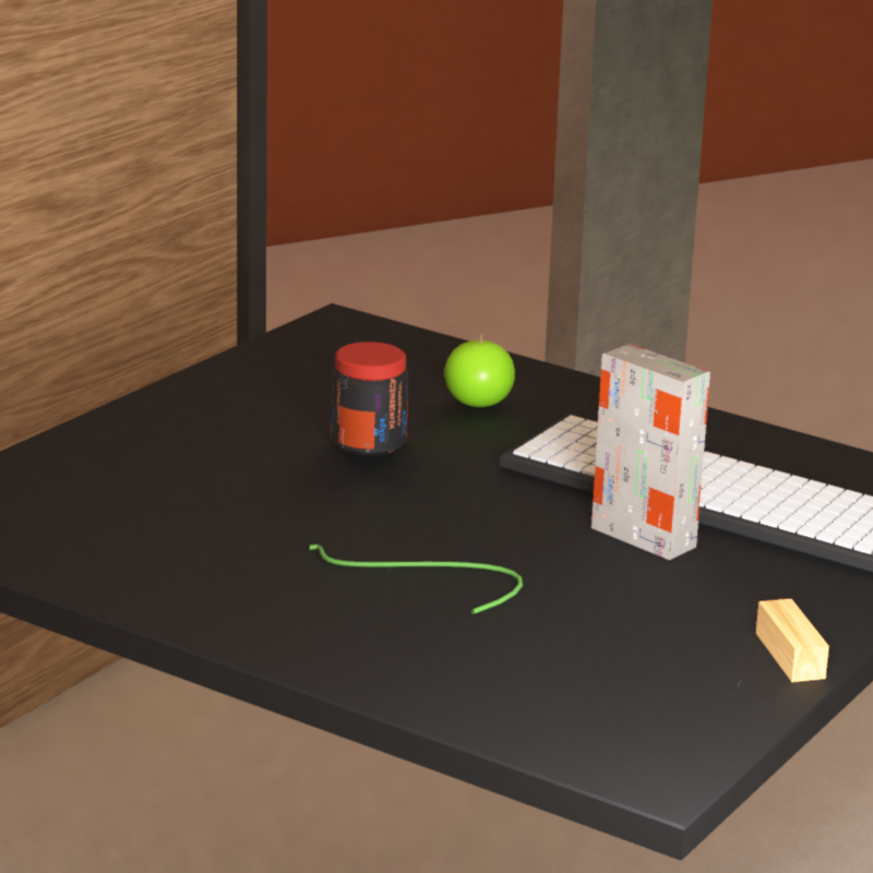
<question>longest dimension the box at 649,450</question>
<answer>Approx. 18 centimetres</answer>
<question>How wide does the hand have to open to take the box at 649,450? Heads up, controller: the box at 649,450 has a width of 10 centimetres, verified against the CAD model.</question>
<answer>10 centimetres</answer>
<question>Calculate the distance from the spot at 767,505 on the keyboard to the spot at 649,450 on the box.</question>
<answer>Approx. 16 centimetres</answer>
